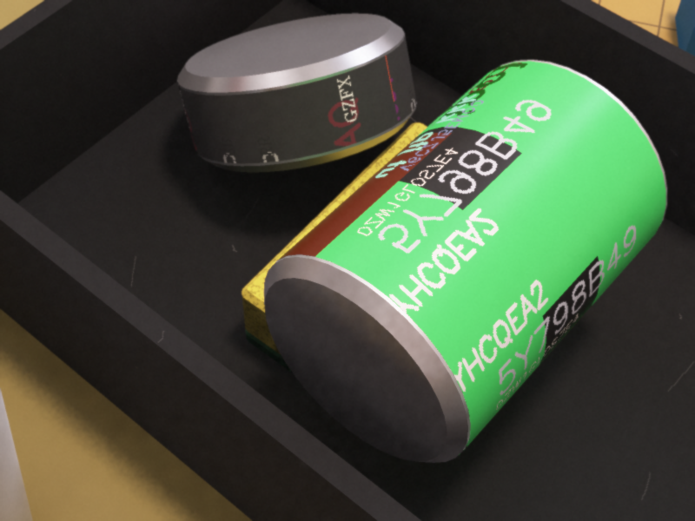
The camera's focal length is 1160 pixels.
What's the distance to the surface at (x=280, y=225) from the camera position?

around 44 centimeters

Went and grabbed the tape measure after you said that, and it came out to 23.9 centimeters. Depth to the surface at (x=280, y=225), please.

23.9 centimeters

